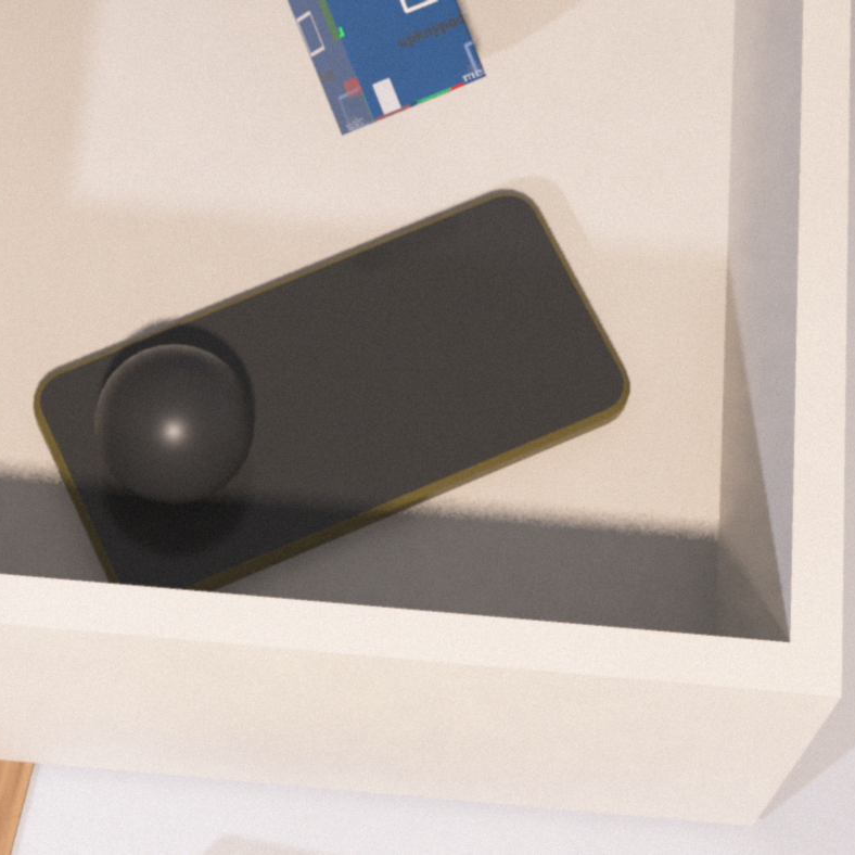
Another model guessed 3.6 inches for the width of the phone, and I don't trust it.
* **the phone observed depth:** 31.7 inches
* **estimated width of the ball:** 1.7 inches
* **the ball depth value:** 29.8 inches
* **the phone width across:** 3 inches
